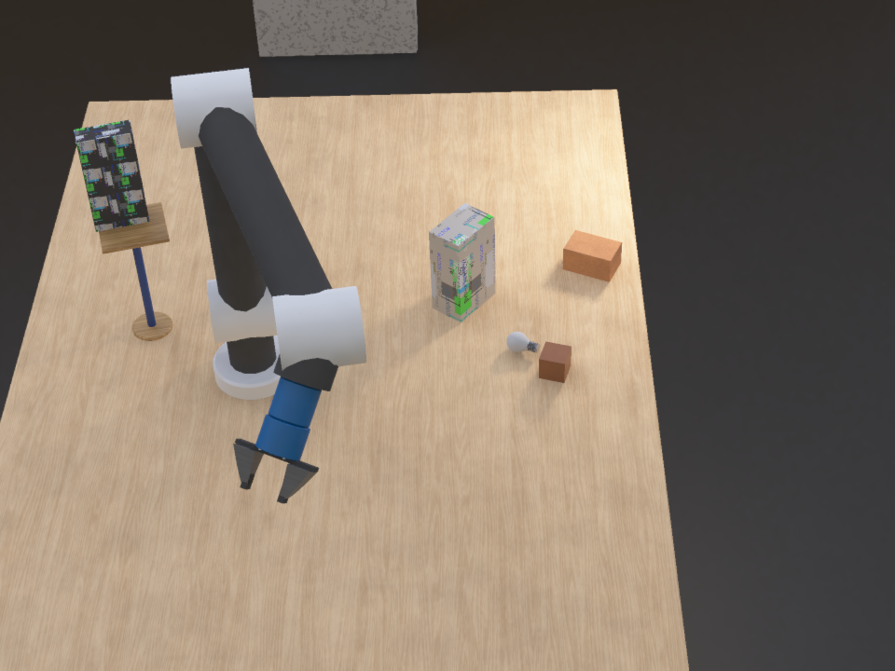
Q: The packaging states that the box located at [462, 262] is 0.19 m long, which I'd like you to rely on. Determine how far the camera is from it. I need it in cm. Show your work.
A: Physical size = 19.0 cm (your figure)
Edges: (461, 205), (463, 321)
Size in pixels = sqrt((463 - 461)^2 + (321 - 205)^2) = 116 px
Focal length ≈ 1680 px
Depth = focal length * physical size / size in pixels = 1680 * 19.0 / 116 = 275.2 cm
